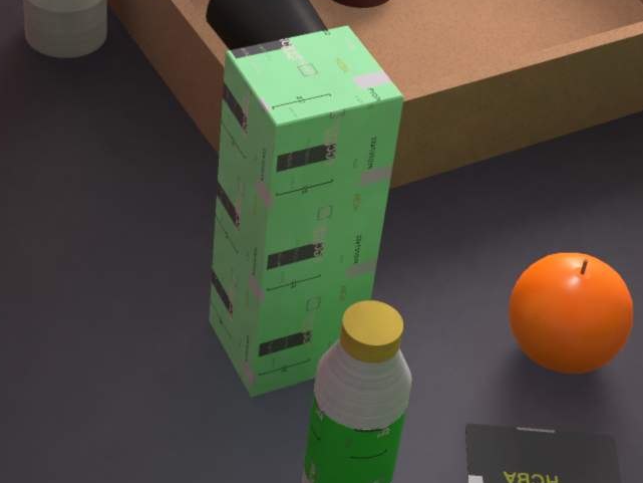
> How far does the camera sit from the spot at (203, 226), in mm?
969 millimetres
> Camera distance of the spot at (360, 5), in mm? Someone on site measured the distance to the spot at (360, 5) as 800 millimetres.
800 millimetres
